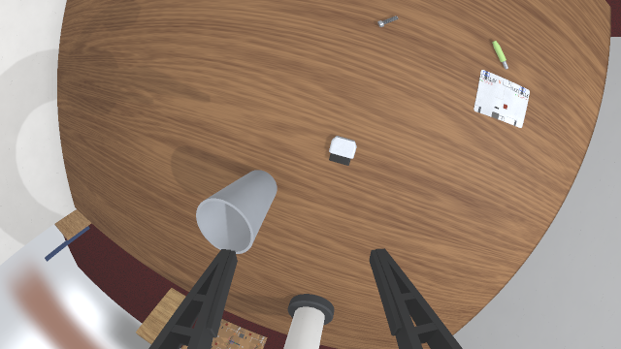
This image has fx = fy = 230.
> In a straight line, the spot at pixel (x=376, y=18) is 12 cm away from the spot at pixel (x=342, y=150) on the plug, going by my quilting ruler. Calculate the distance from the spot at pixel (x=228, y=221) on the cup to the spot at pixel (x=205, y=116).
11.1 cm
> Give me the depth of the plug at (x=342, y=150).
20.2 cm
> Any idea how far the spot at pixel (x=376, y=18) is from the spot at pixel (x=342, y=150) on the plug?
12 cm
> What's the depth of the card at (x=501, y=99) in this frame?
15.8 cm
